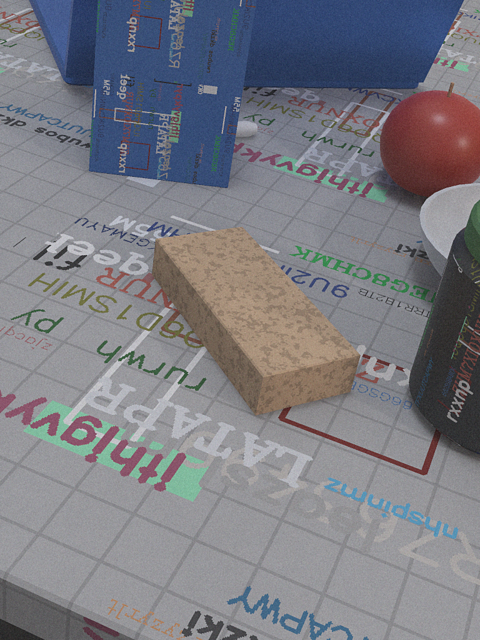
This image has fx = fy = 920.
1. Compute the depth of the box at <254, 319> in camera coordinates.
472mm.
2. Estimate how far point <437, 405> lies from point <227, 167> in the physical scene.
256mm.
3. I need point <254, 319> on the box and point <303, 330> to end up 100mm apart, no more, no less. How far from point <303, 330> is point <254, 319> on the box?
26mm.
